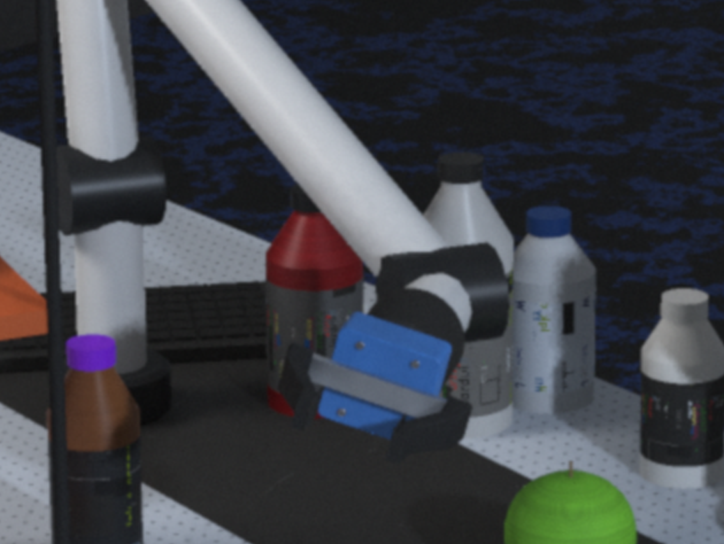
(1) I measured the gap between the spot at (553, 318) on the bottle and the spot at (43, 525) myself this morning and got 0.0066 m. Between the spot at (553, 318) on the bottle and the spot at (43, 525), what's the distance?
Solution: 0.0066 m can't be right. It looks like about 0.39 m.
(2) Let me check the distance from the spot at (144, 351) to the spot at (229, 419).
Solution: 0.07 m
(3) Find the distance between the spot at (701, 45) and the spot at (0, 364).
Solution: 3.84 m
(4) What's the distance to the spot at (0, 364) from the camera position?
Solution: 2.84 m
